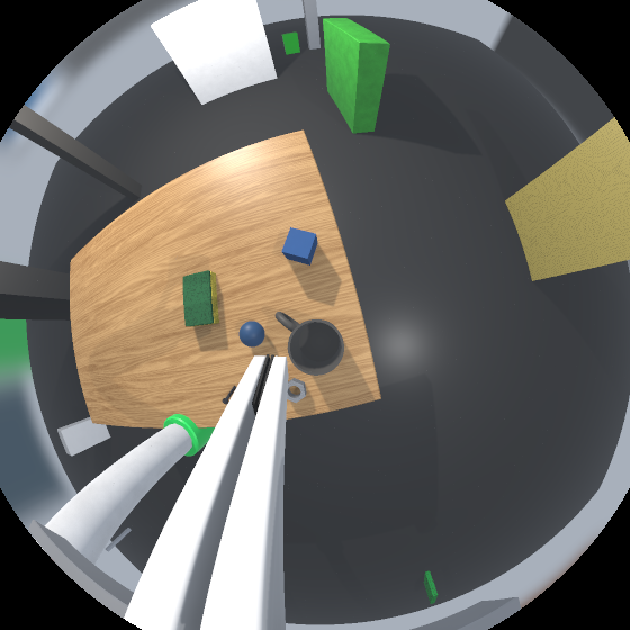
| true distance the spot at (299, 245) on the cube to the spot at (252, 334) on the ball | 14 cm |
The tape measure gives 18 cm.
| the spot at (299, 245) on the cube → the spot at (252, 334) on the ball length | 18 cm |
